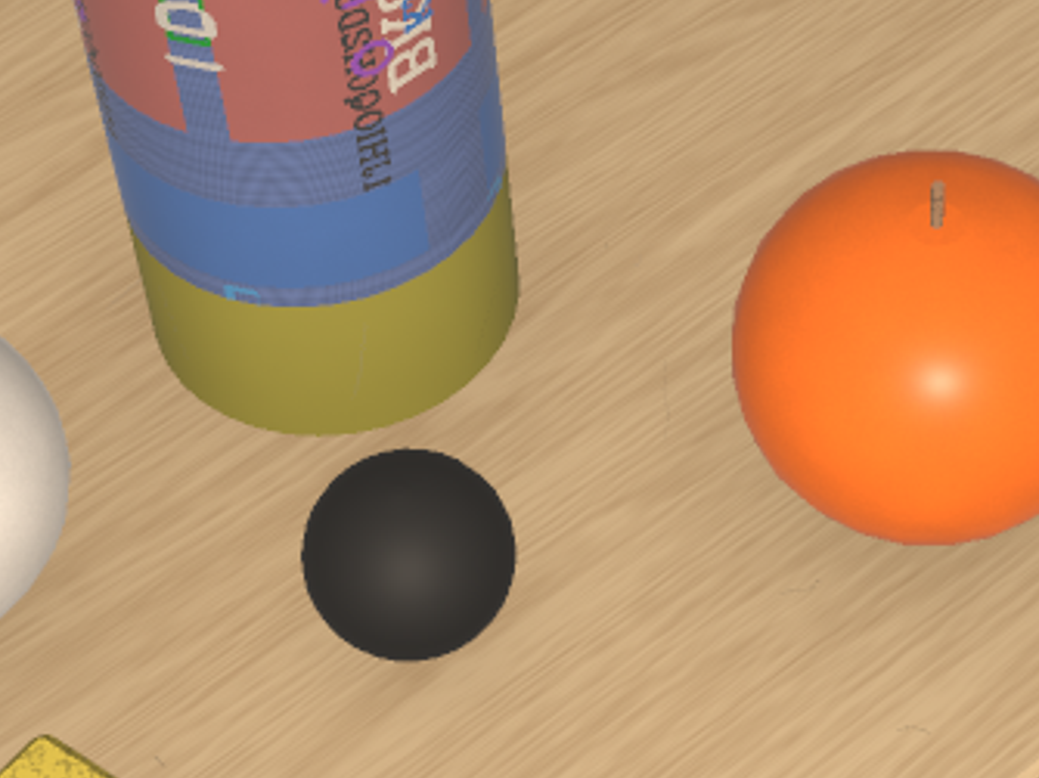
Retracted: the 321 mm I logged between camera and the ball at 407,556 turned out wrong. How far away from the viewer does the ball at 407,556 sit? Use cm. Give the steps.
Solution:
Real size ≈ 3.9 cm
Endpoints: (302, 554), (516, 554)
Apparent size = 516 - 302 = 214 px
Focal length ≈ 3160 px
Distance from the camera = focal length × real size / apparent size = 3160 × 3.9 / 214 = 57.6 cm
